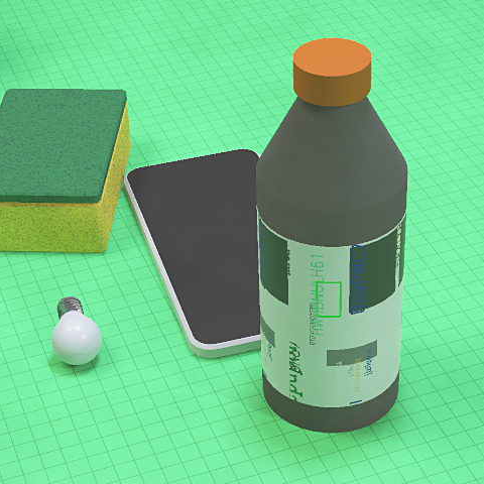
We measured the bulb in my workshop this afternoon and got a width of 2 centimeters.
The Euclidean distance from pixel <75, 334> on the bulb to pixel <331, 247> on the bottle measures 14.2 centimeters.
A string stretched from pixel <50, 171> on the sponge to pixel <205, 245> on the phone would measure 8.5 centimeters.
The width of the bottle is 5.8 centimeters.
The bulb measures 2 centimeters across.
